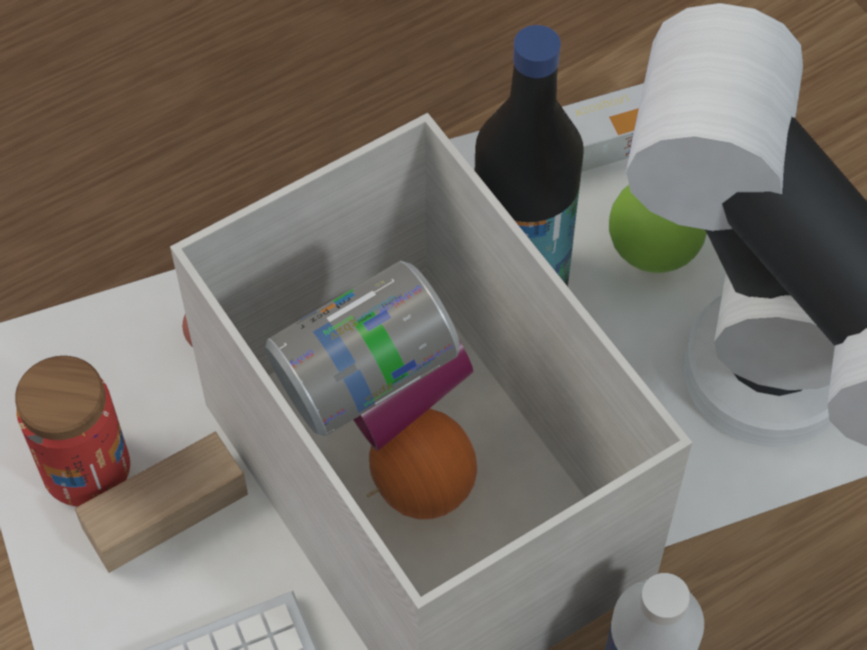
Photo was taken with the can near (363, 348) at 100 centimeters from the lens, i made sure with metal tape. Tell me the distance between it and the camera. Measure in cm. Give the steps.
Depth ~ 100.0 cm (your figure)
There's nothing to calculate: the depth is 100.0 cm.
